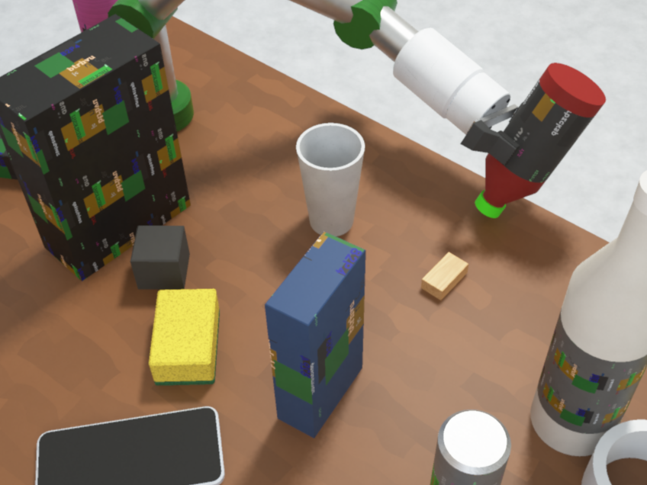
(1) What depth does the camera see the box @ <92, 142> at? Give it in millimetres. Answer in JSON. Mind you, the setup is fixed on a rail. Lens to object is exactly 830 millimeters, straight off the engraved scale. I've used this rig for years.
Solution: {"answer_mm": 830}
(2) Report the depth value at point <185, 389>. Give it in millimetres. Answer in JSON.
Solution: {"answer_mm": 838}
